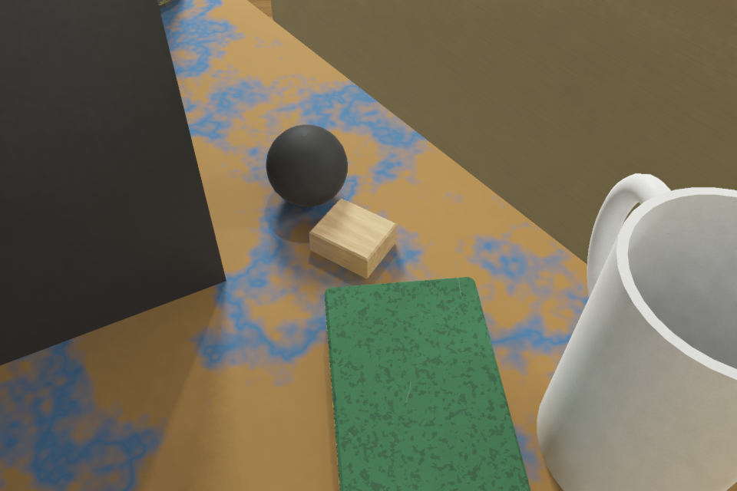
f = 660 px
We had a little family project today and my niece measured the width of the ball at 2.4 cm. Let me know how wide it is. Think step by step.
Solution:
Physical span ≈ 2.4 cm, as given
Answer: 2.4 cm
